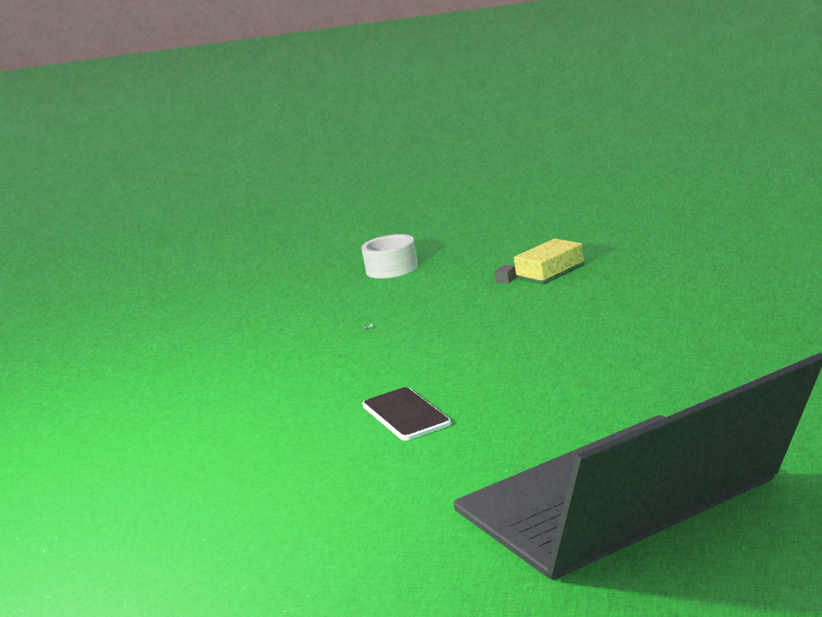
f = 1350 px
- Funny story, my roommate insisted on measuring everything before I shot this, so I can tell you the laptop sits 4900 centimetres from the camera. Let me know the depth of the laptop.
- Roughly 132 centimetres. The 4900 centimetres figure must have the wrong number or unit.
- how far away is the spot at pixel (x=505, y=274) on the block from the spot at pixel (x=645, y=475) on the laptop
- 92 centimetres
